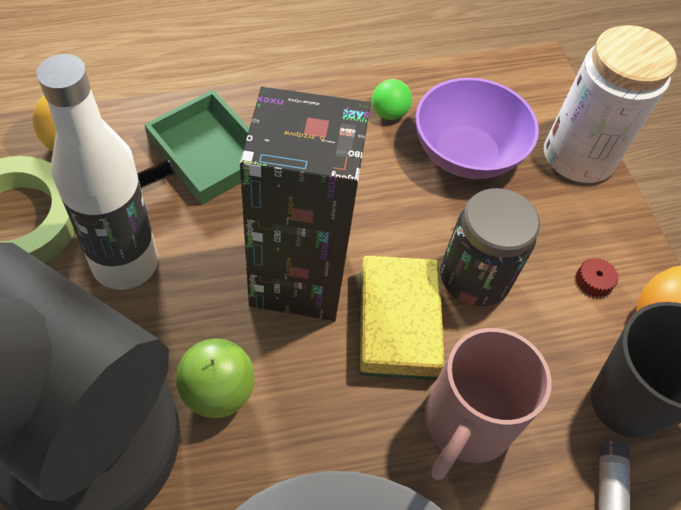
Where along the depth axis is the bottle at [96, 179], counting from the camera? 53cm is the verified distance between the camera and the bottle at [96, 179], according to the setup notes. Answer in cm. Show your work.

Depth ≈ 53.0 cm (from the question)
So the depth is 53.0 cm.
